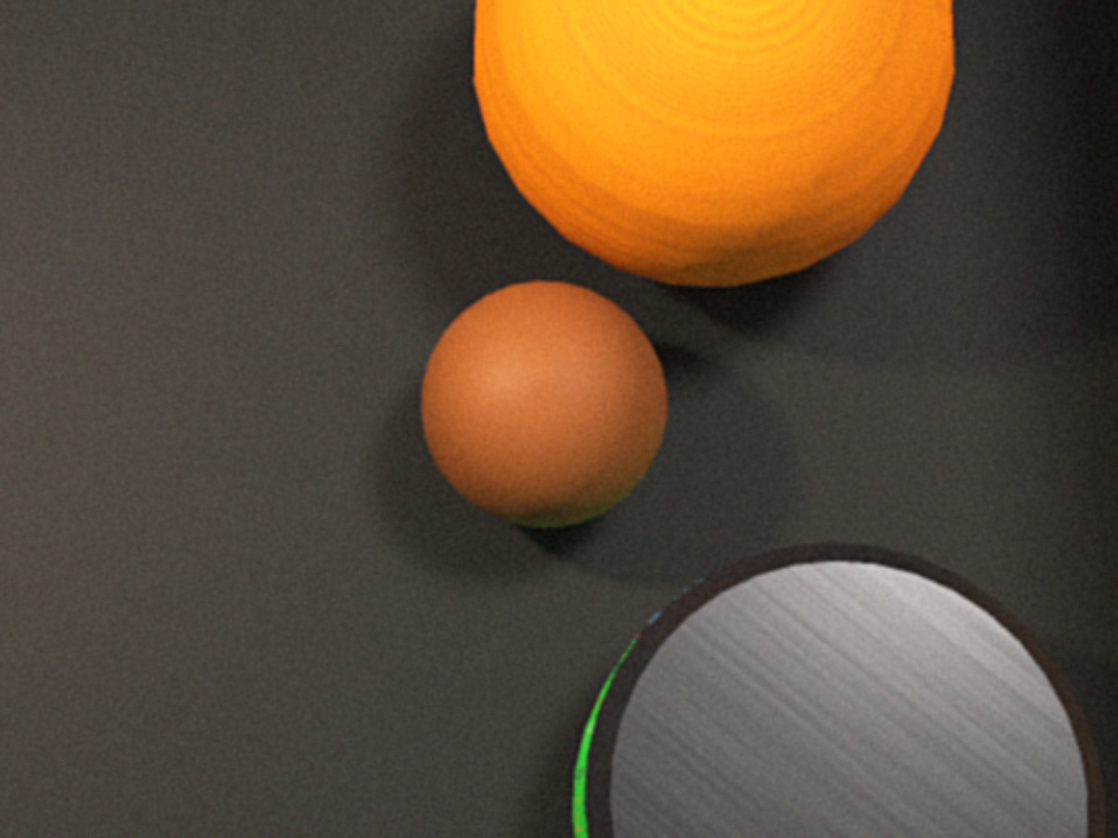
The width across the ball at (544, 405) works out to 4.1 cm.
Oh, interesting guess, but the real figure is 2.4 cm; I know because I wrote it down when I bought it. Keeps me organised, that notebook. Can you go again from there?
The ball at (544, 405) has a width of 2.4 cm.
